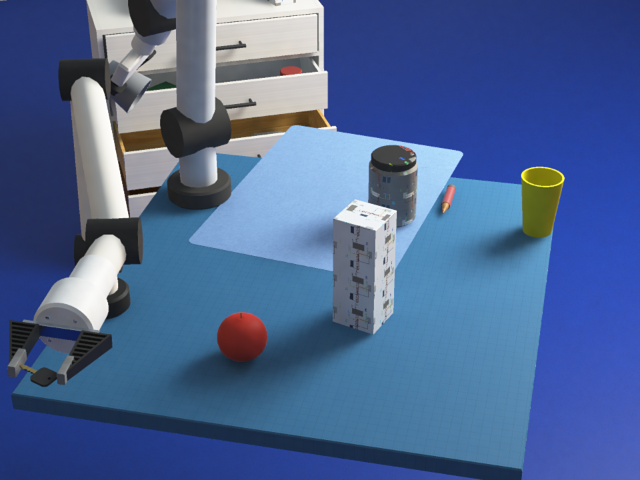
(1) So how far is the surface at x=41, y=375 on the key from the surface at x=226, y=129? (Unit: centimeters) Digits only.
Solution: 89
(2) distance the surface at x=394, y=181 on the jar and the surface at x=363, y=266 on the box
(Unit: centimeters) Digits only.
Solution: 32
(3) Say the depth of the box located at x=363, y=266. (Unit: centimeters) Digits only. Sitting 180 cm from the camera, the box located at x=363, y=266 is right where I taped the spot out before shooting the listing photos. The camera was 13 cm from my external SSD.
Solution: 180
